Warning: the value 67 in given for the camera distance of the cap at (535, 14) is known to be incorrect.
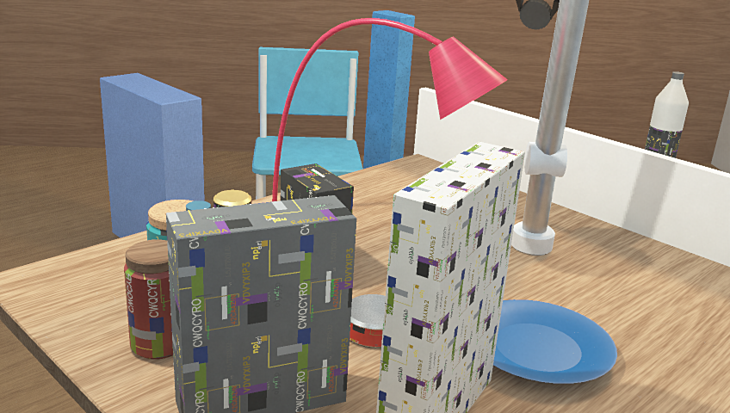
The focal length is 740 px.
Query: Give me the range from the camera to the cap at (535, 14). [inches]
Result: Roughly 54.1 in.
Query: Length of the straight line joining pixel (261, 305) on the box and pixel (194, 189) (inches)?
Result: Roughly 90.4 in.
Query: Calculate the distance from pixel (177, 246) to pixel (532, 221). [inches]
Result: Roughly 27.2 in.
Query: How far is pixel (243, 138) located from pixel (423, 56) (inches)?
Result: Roughly 46.2 in.
